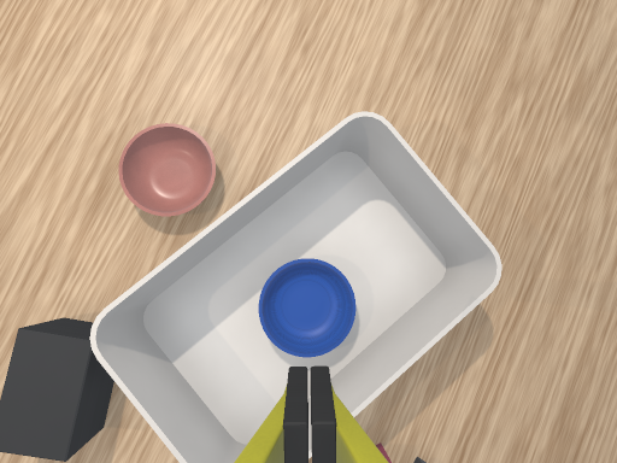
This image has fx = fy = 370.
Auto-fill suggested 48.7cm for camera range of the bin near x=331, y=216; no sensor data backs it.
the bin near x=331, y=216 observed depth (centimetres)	34.6
